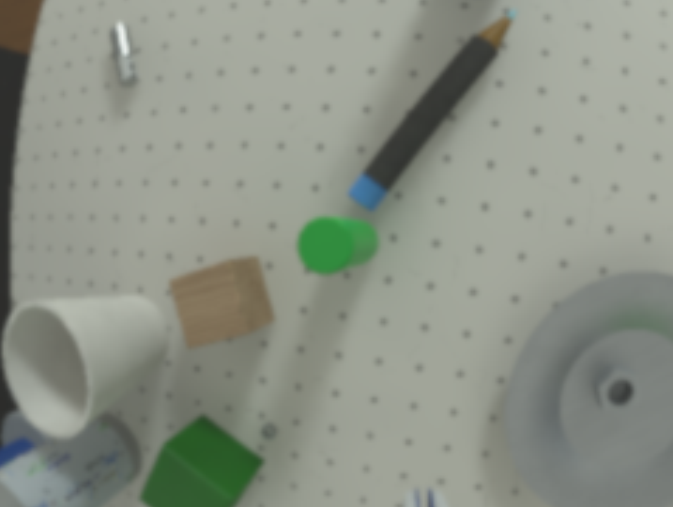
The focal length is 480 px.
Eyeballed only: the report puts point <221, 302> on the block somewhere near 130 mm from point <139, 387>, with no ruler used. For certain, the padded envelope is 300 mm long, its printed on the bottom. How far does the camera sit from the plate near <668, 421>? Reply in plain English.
The plate near <668, 421> has a depth from the camera of 232 mm.

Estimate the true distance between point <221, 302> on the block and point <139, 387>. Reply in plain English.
Straight-line distance, point <221, 302> on the block to point <139, 387>: 129 mm.

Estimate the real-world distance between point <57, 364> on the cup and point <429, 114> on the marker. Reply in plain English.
Point <57, 364> on the cup and point <429, 114> on the marker are 278 mm apart.

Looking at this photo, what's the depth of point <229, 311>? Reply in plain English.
The depth of point <229, 311> is 258 mm.

